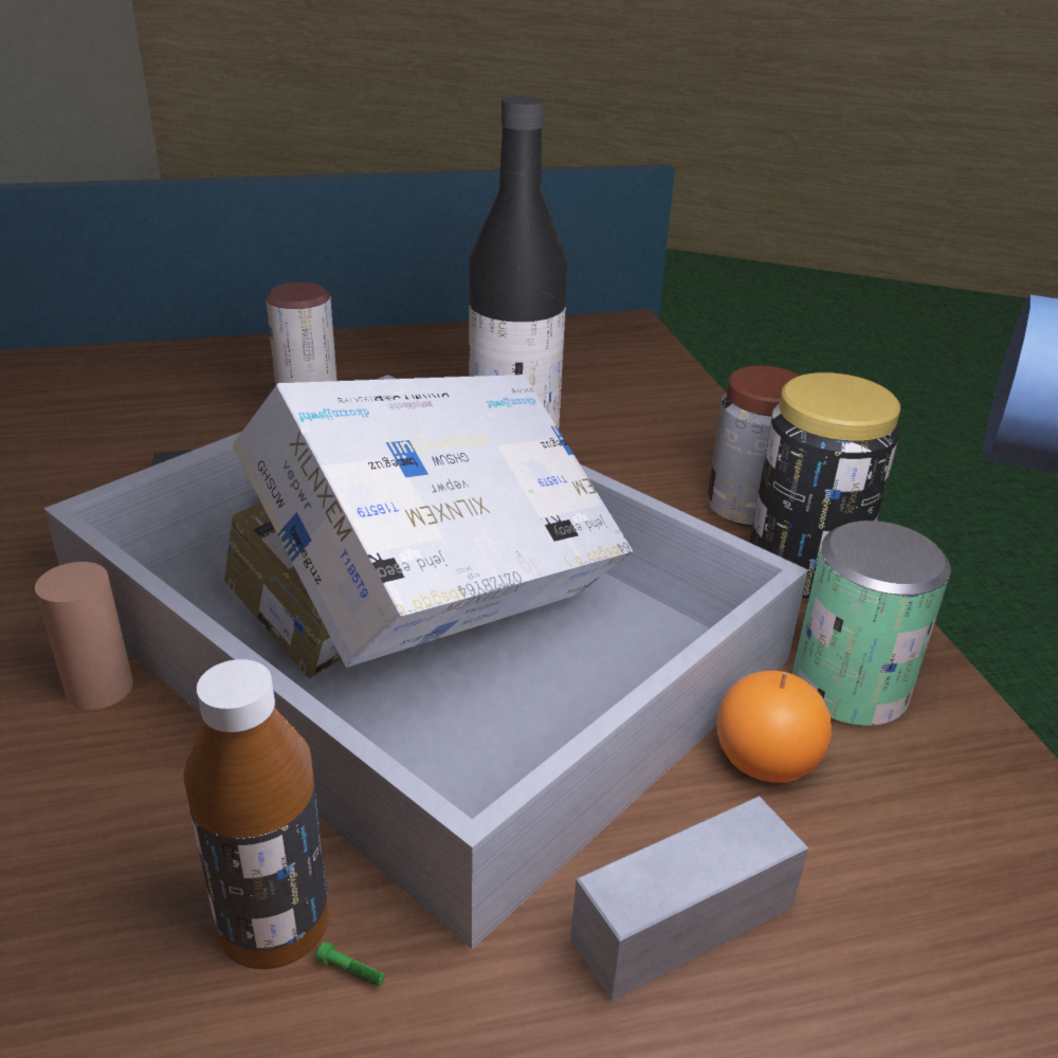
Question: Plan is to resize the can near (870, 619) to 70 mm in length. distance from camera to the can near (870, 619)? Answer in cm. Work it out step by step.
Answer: True size ≈ 12.6 cm
Endpoints: (835, 719), (896, 524)
Size in the image = sqrt((896 - 835)^2 + (719 - 524)^2) = 204 px
Focal length ≈ 1030 px
Distance from the camera = focal length * true size / size in the image = 1030 * 12.6 / 204 = 63.6 cm
